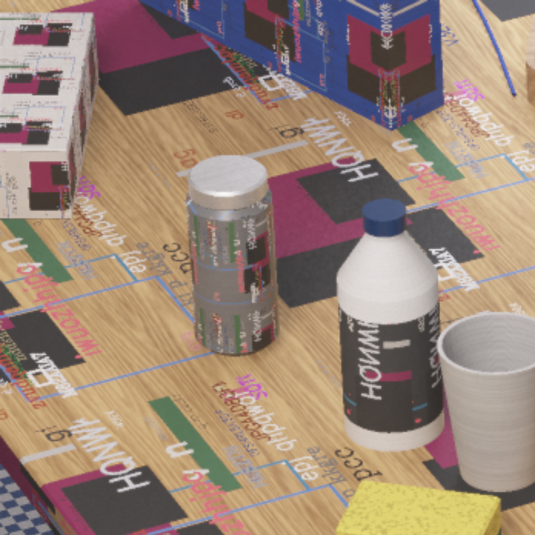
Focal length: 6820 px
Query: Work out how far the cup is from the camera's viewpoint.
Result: 4.59m
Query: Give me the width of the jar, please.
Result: 0.06m
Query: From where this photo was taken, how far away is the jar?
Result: 4.74m
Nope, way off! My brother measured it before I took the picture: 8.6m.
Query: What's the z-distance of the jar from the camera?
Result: 8.6m
